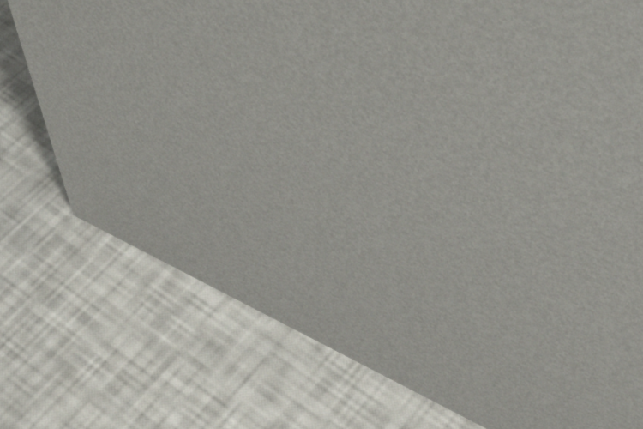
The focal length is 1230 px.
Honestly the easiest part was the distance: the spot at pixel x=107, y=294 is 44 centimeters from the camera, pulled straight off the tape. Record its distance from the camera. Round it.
44 centimeters

